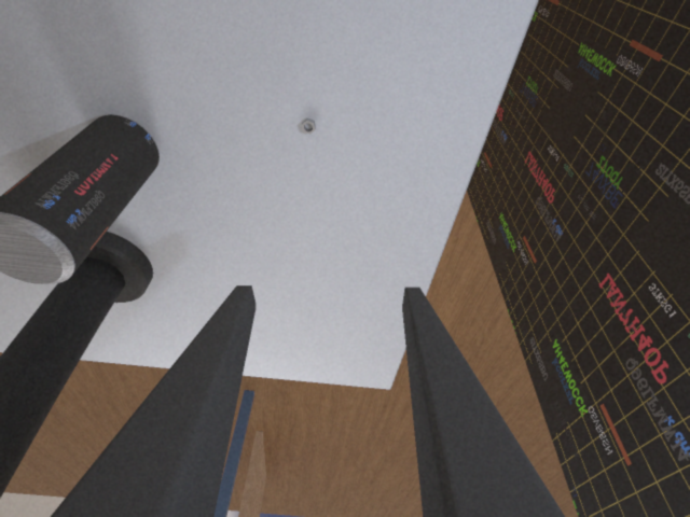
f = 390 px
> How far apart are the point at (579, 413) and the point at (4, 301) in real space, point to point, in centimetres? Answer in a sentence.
Taking depth into account, the point at (579, 413) and the point at (4, 301) are 72 centimeters apart.
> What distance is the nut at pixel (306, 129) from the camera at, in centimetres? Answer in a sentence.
Relative to the camera, the nut at pixel (306, 129) sits at a depth of 30 centimeters.
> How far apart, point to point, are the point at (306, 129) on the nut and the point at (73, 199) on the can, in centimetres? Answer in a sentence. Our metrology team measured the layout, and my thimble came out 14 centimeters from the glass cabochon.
The distance from the point at (306, 129) on the nut to the point at (73, 199) on the can is 16 centimeters.
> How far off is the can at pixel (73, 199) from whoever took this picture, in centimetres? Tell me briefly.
The can at pixel (73, 199) sits 23 centimeters from the camera.
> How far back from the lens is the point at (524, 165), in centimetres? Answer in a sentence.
The range from the camera to the point at (524, 165) is 71 centimeters.
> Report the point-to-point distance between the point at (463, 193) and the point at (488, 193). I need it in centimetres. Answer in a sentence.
The distance from the point at (463, 193) to the point at (488, 193) is 58 centimeters.
